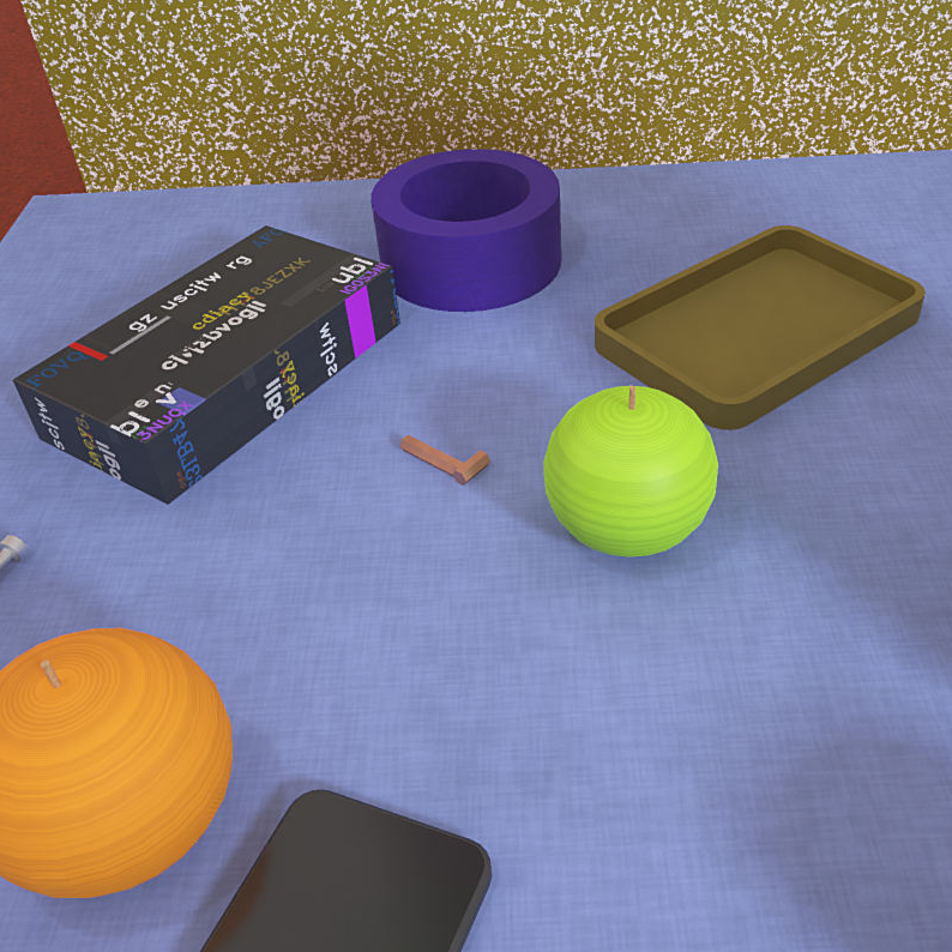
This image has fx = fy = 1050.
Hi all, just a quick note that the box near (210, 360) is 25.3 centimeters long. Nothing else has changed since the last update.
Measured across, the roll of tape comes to 14.1 centimeters.
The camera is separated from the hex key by 66.7 centimeters.
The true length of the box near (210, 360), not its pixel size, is 25.3 centimeters.
